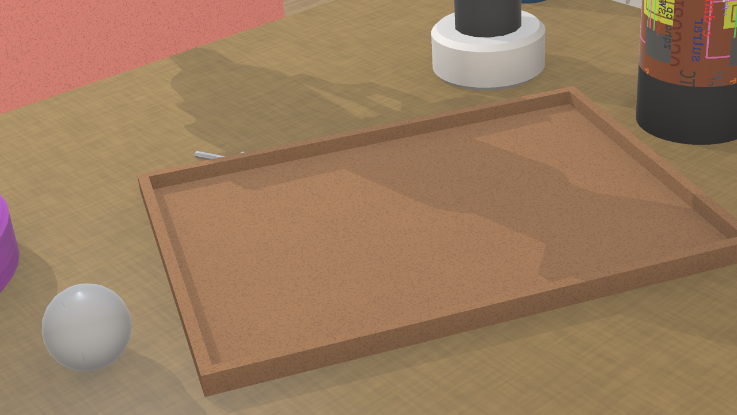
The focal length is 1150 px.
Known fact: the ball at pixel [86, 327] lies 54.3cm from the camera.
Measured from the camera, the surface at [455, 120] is 76.7cm away.
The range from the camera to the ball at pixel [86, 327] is 54.3cm.
